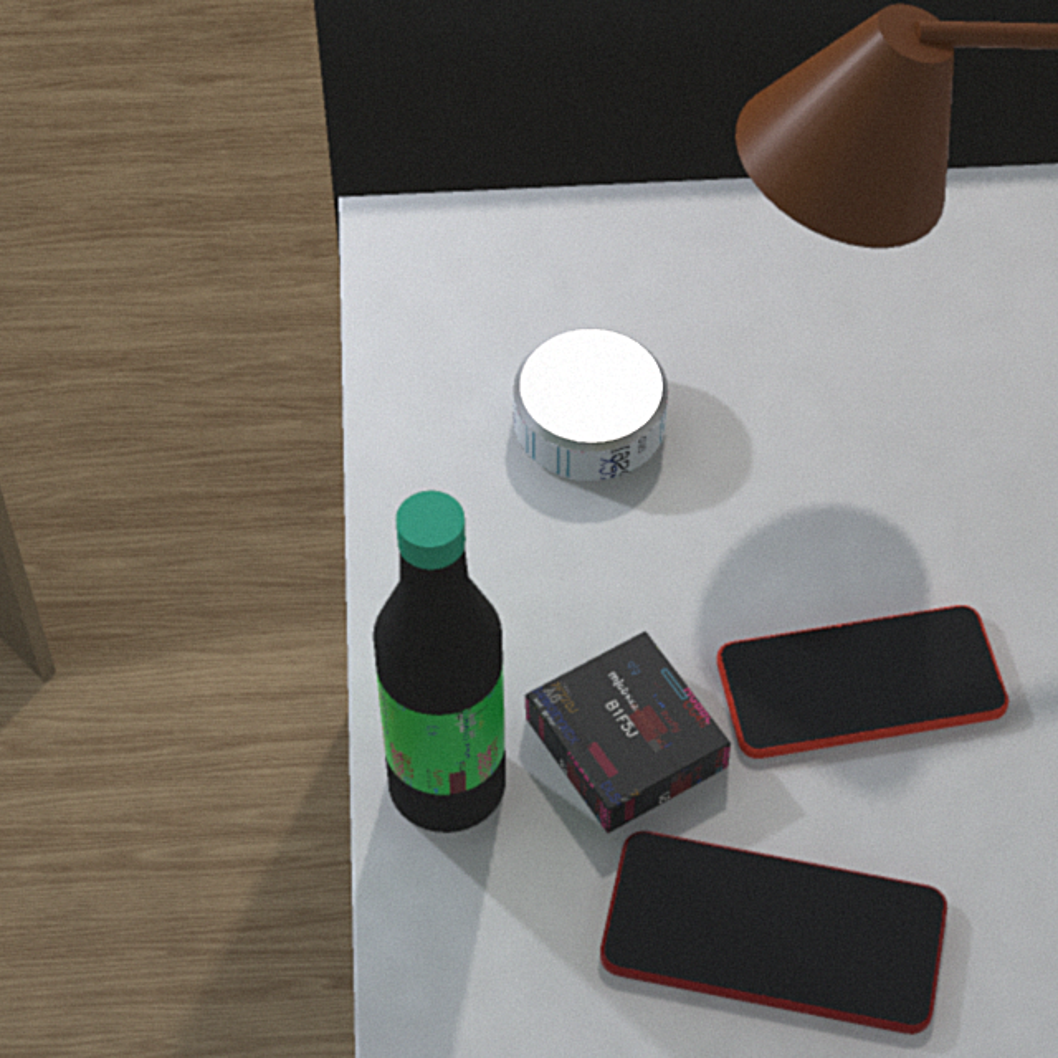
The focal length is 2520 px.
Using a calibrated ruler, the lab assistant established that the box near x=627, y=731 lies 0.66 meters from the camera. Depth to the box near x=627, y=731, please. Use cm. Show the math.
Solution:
Distance from the camera = 66.0 cm (from the question)
There's nothing to calculate: the depth is 66.0 cm.
